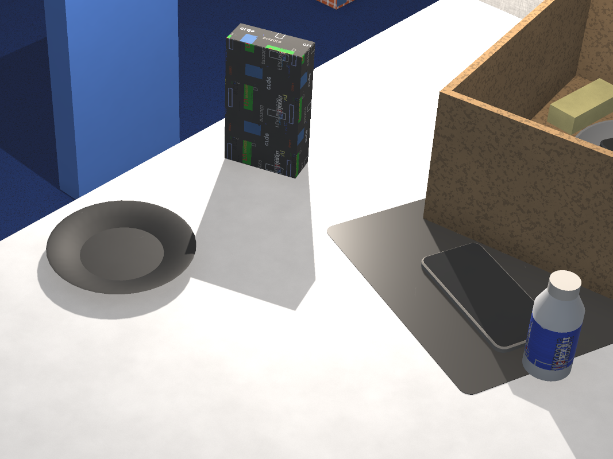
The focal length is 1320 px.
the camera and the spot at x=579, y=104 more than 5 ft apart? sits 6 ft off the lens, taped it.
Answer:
yes
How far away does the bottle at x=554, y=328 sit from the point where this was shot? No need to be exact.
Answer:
approx. 5 ft
